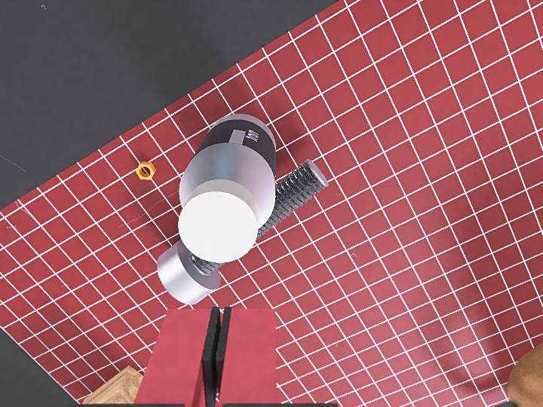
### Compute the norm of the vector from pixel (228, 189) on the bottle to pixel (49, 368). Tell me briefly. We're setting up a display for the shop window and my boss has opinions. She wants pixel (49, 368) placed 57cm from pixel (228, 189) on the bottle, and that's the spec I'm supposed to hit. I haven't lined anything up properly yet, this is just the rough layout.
26.4cm

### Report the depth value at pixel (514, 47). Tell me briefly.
That's 23.5cm.

